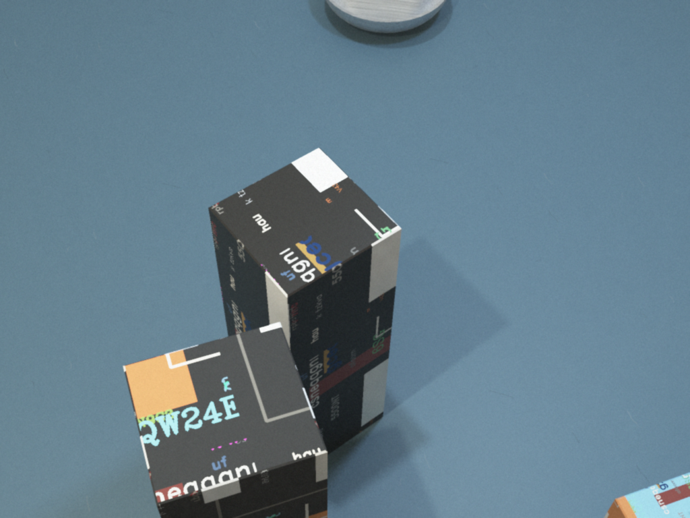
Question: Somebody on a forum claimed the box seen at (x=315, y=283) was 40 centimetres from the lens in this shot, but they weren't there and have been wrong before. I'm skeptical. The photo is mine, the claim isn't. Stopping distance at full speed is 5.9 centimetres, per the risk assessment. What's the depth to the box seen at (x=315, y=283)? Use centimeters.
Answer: 45.1

